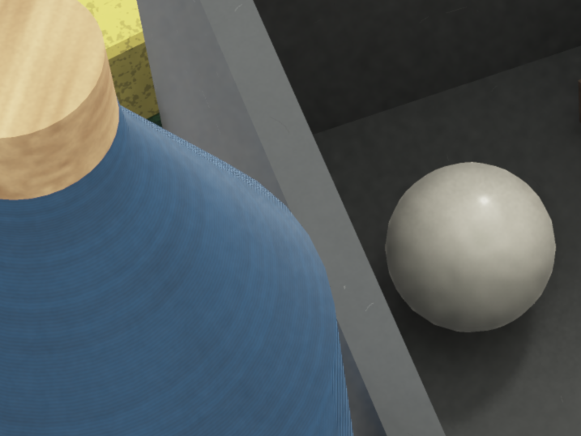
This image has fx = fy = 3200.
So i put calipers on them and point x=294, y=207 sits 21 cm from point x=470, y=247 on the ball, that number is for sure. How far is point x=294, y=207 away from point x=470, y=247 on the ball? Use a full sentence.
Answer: Measured in 3D, the distance from point x=470, y=247 on the ball to point x=294, y=207 is 21 cm.
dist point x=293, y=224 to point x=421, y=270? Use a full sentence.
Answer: In the real scene, point x=293, y=224 and point x=421, y=270 are separated by 32.7 cm, point to point.
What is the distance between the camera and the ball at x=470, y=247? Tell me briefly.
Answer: The depth of the ball at x=470, y=247 is 108.2 cm.
